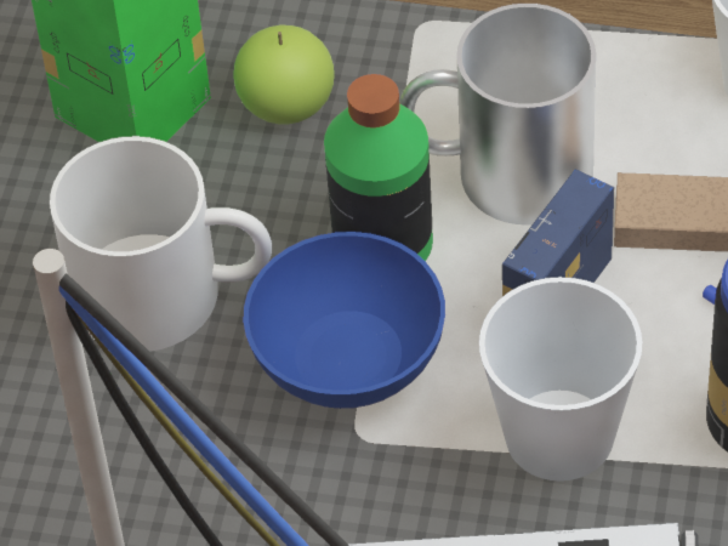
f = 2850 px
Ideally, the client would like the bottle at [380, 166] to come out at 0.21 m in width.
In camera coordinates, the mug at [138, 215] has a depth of 1.74 m.
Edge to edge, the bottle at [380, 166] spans 0.06 m.
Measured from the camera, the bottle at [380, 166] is 1.66 m away.
